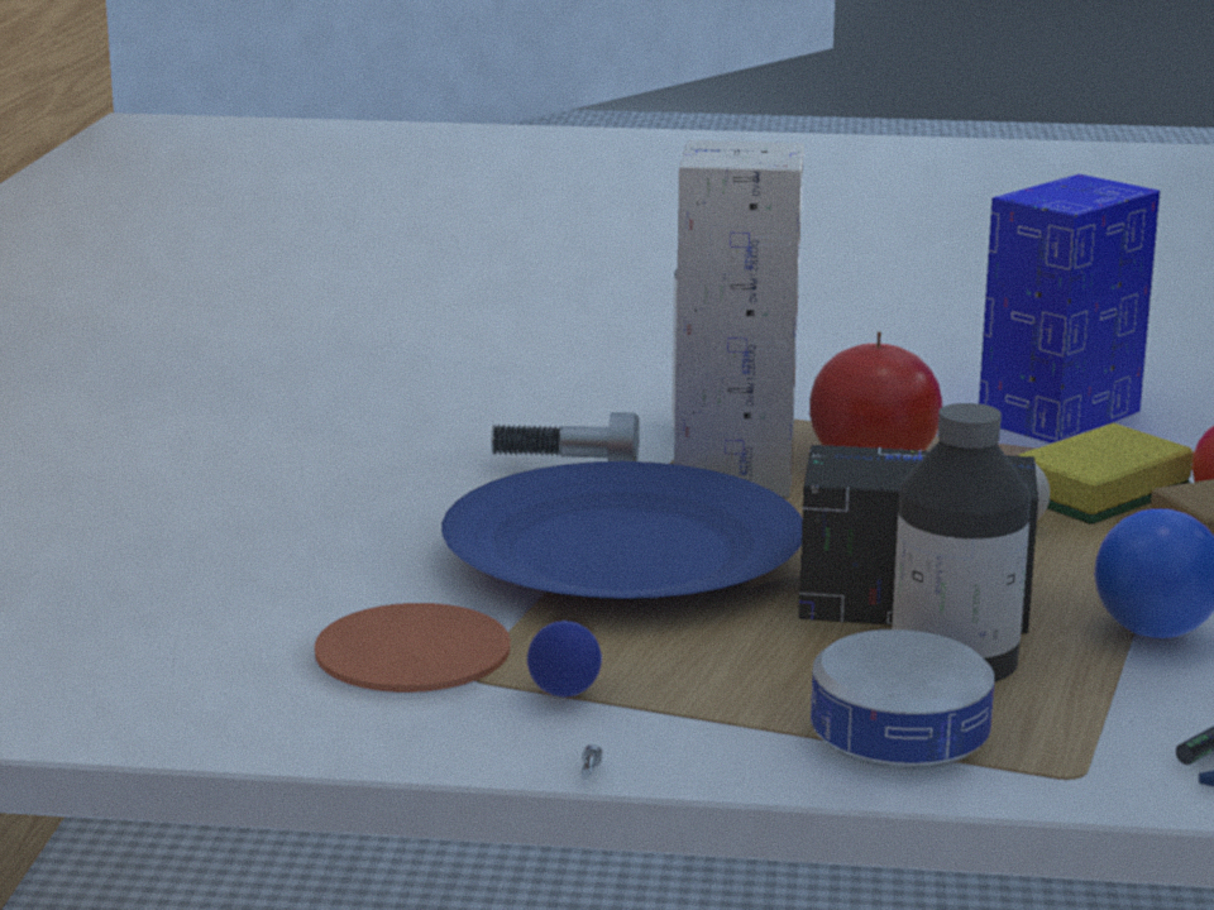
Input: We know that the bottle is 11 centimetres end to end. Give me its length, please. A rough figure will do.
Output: 11 centimetres
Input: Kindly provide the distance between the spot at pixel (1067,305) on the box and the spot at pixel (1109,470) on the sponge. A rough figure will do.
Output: 13 centimetres
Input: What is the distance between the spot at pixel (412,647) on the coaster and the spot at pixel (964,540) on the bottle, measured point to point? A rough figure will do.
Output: 27 centimetres
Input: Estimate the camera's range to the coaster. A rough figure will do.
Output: 110 centimetres
